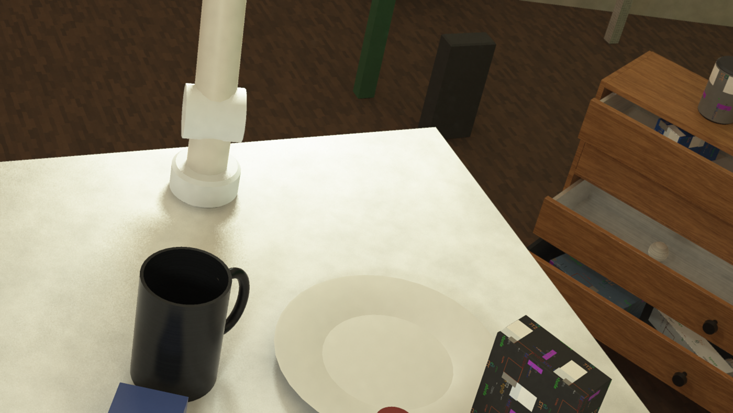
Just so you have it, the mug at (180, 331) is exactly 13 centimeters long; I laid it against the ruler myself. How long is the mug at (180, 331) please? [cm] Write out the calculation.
Real span ≈ 13.0 cm (from the question)
So the length is 13.0 cm.
